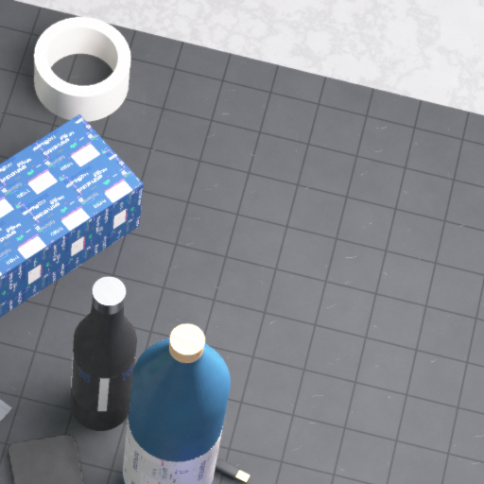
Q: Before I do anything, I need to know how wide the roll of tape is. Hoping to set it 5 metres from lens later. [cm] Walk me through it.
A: Distance from the camera ≈ 235.7 cm
Edges: (34, 65), (129, 73)
Size in the image = √((129 - 34)² + (73 - 65)²) = 95 px
Focal length ≈ 2230 px
Physical size = distance from the camera × size in the image / focal length = 235.7 × 95 / 2230 = 10.0 cm
